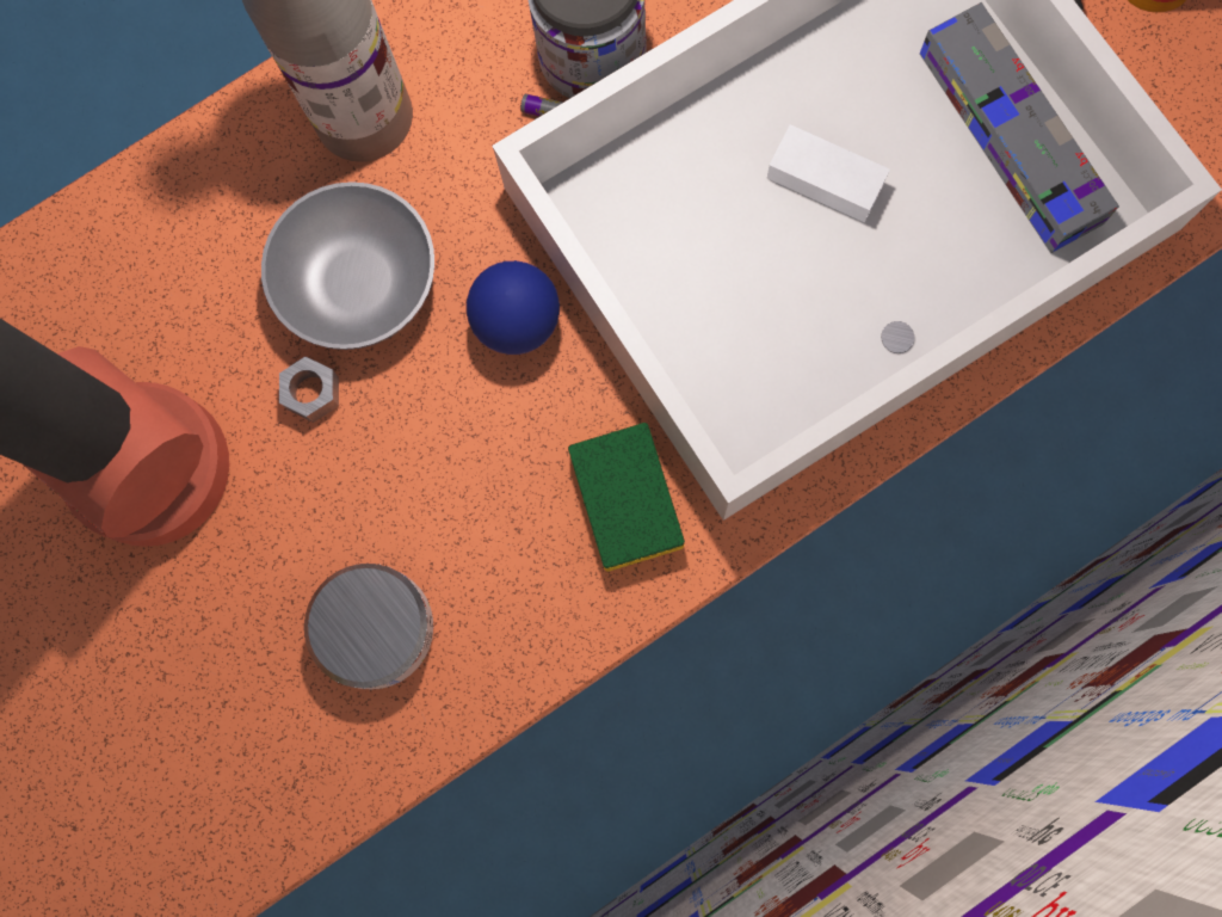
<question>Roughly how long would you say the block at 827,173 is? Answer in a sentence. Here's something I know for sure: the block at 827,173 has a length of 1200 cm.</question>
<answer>That 1200 cm doesn't fit this picture. I'd estimate 8 cm.</answer>
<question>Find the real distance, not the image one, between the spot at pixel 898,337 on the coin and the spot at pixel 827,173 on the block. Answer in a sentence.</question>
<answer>It comes to 13 cm.</answer>
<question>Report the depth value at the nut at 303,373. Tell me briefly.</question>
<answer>98 cm.</answer>
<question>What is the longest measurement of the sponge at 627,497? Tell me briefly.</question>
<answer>Roughly 9 cm.</answer>
